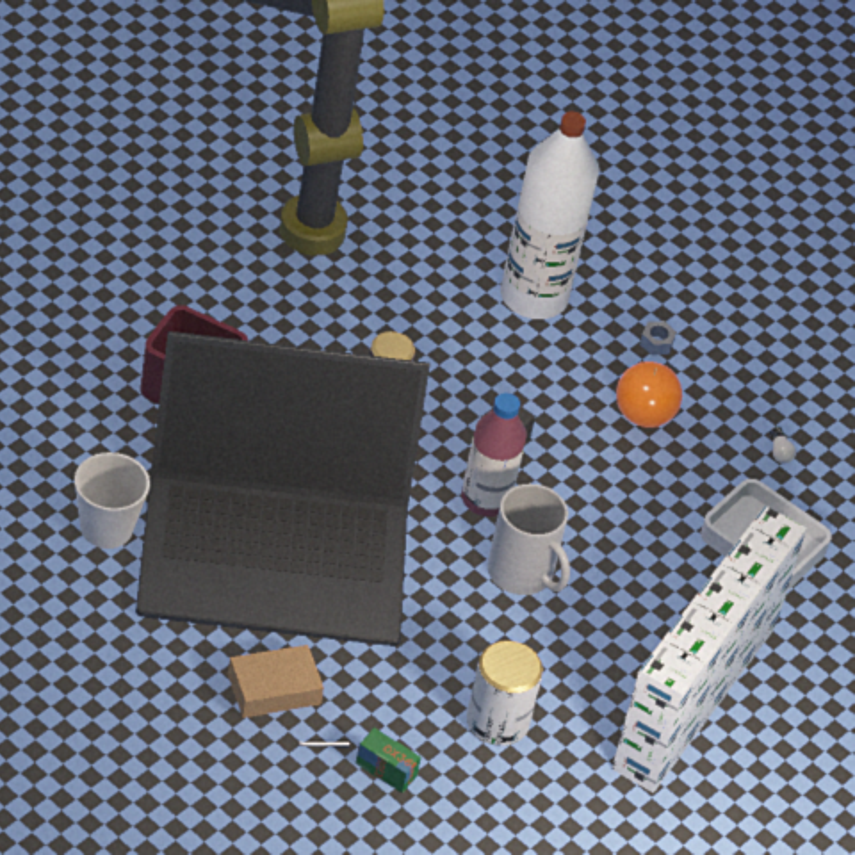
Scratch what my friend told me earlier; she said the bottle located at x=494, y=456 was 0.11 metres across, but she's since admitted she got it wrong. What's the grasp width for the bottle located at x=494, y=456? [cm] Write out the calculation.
Distance ~ 503.3 cm
Opposite edges: (470, 449), (519, 460)
Apparent size = sqrt((519 - 470)**2 + (460 - 449)**2) = 50 px
Focal length ~ 4230 px
Actual size = distance * apparent size / focal length = 503.3 * 50 / 4230 = 5.9 cm
